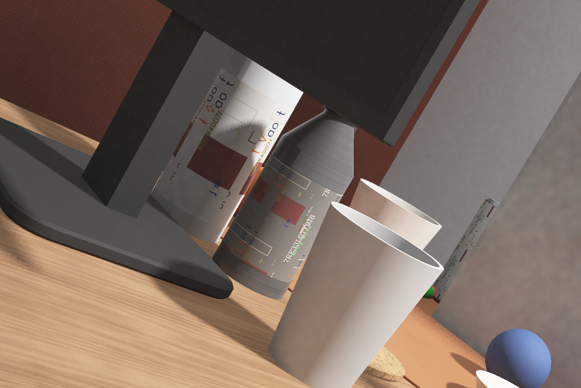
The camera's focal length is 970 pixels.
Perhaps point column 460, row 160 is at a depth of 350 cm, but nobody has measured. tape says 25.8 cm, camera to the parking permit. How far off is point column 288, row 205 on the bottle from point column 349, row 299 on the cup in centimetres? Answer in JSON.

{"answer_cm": 15.7}

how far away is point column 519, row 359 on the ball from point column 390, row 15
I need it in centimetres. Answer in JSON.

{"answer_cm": 43.4}

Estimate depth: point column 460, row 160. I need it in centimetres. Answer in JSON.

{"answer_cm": 220.9}

